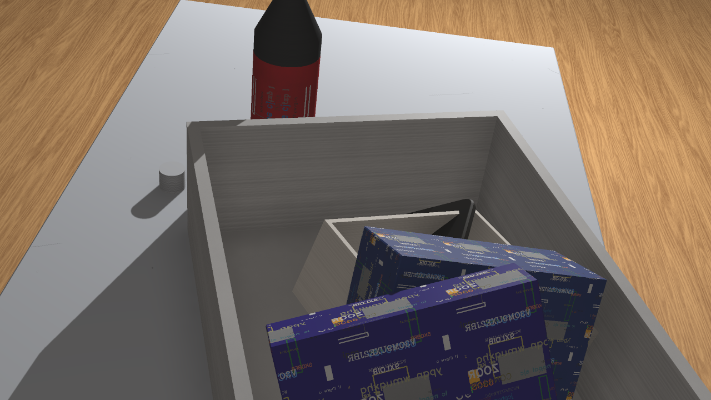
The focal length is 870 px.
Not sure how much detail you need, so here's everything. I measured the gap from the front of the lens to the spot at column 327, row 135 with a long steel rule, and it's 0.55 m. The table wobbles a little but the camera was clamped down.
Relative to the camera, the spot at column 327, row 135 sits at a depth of 0.55 m.
